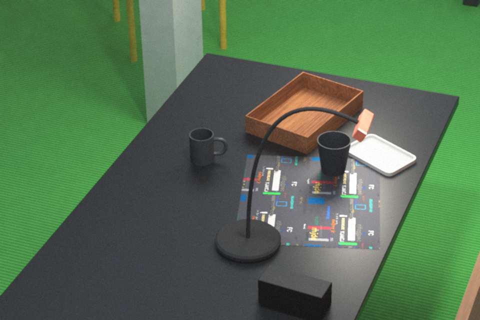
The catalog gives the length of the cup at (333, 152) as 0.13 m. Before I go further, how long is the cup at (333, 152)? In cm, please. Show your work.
Physical size = 13.0 cm (from the question)
No estimate is needed, so the answer is 13.0 cm.
